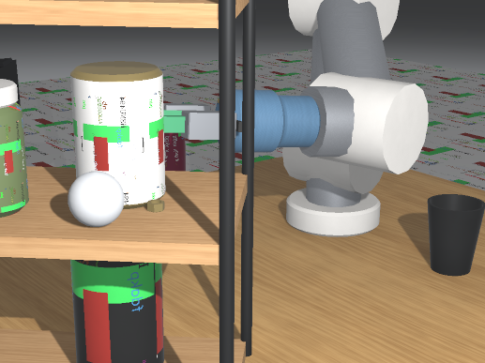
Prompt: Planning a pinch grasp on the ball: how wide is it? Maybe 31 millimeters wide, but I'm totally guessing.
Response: 42 millimeters.

